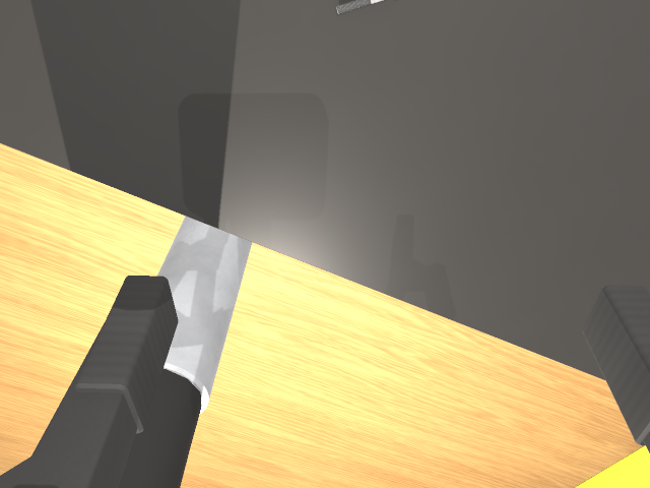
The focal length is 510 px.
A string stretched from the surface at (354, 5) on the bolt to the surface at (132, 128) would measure 15.5 cm.
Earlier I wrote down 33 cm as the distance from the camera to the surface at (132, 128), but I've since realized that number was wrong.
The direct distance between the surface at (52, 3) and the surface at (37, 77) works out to 4.7 cm.
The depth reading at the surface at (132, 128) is 32 cm.
